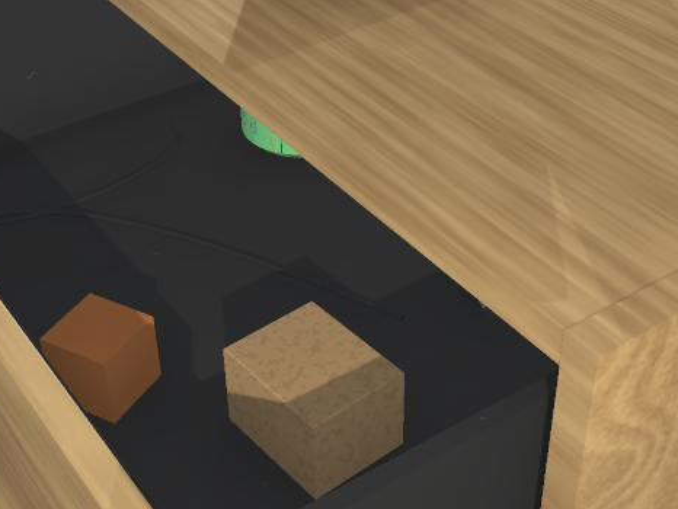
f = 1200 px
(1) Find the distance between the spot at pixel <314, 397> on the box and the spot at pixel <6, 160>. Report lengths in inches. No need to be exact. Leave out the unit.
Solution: 12
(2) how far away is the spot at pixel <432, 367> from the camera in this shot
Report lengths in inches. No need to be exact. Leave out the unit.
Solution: 22
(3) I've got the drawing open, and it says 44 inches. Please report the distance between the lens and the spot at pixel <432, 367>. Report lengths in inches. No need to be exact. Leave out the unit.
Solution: 44
